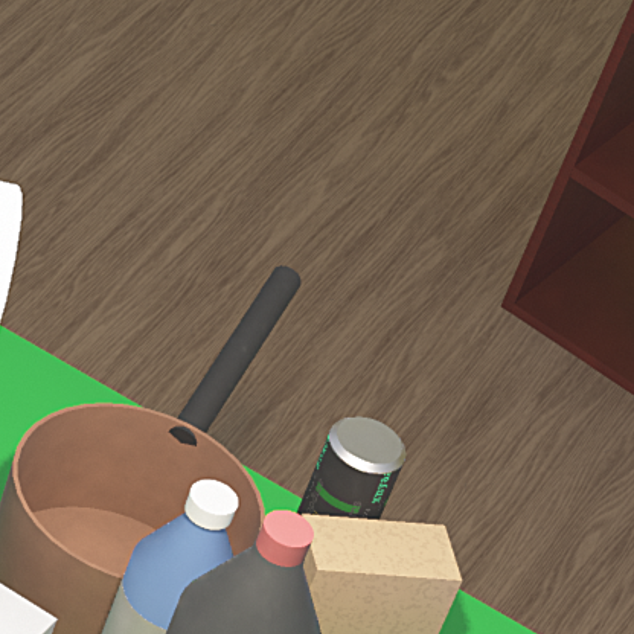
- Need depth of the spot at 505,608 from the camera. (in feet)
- Close to 12.7 ft.
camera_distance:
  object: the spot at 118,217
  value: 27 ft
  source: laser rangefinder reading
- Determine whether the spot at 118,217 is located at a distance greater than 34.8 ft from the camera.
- No.
